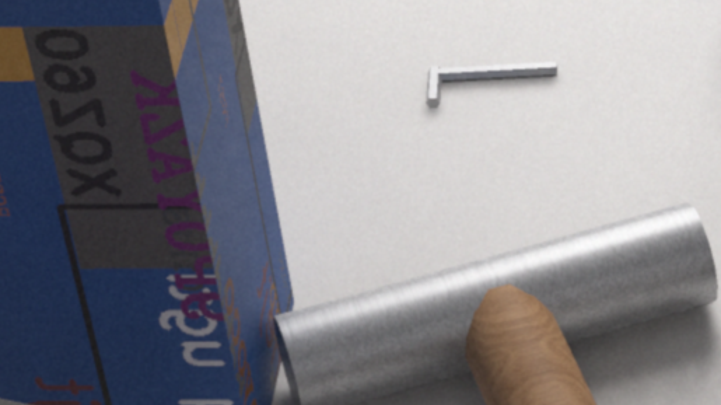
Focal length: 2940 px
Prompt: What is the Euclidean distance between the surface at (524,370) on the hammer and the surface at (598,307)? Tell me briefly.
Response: roughly 1.4 in

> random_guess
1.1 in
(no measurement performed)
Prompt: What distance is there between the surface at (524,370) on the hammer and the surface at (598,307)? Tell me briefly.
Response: Close to 1.4 in.

